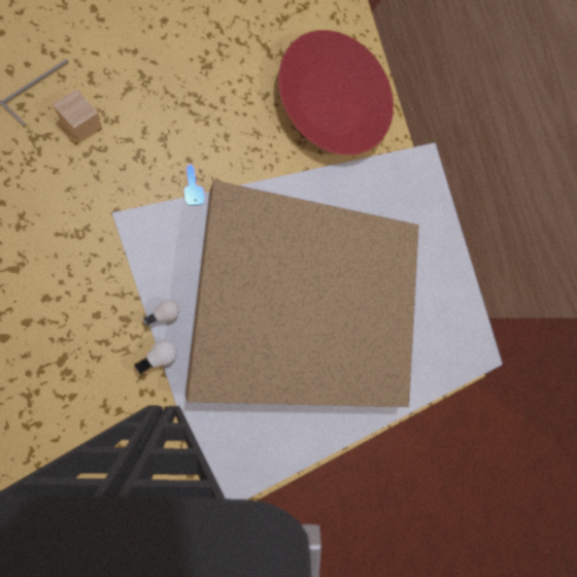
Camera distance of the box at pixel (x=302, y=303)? 15.9 in
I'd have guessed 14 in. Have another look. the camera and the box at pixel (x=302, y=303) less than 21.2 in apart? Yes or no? Yes
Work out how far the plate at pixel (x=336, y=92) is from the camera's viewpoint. 18.8 in
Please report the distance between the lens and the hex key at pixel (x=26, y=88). 14.3 in
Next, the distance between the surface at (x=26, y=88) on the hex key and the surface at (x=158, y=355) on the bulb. 11.5 in
